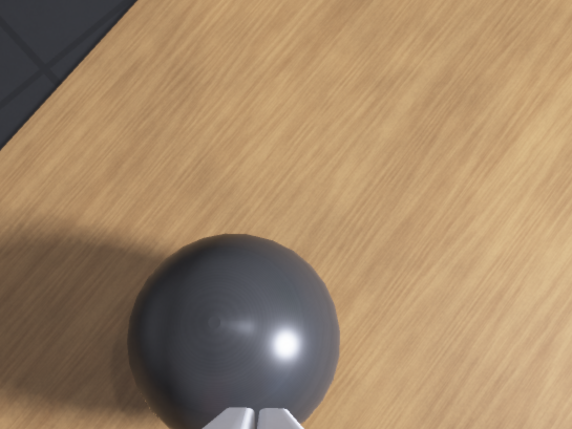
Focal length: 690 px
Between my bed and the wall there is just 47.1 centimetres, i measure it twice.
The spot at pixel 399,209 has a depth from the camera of 26 centimetres.
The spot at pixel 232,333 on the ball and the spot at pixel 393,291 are 8.5 centimetres apart.
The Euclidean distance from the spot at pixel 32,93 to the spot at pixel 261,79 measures 9.9 centimetres.
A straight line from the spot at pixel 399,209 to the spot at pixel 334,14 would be 9 centimetres long.
